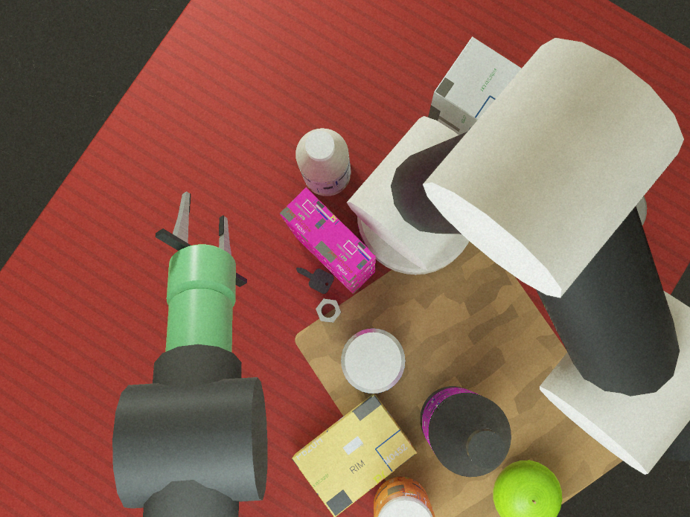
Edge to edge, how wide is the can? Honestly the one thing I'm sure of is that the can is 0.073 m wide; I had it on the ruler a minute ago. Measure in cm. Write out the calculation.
True size = 7.3 cm (from the question)
There's nothing to calculate: the width is 7.3 cm.
